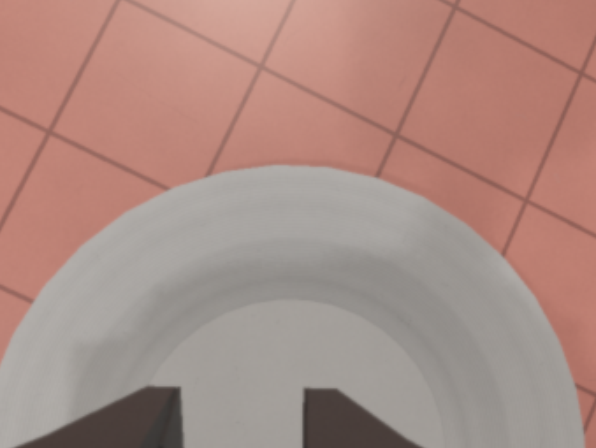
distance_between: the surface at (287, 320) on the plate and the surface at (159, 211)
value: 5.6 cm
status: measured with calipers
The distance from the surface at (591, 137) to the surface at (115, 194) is 17.2 cm.
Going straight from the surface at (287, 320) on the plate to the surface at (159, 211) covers 5.6 cm.
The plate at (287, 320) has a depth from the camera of 26.5 cm.
